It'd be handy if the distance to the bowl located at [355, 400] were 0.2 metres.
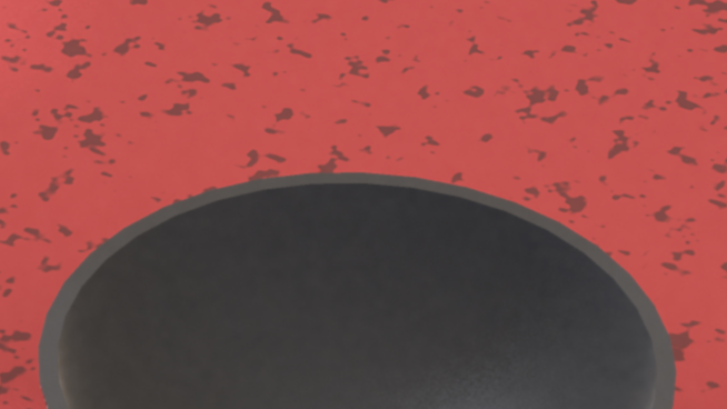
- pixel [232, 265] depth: 0.863 metres.
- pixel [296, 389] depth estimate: 0.867 metres.
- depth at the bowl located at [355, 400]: 0.868 metres.
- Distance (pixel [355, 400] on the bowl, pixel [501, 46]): 0.116 metres.
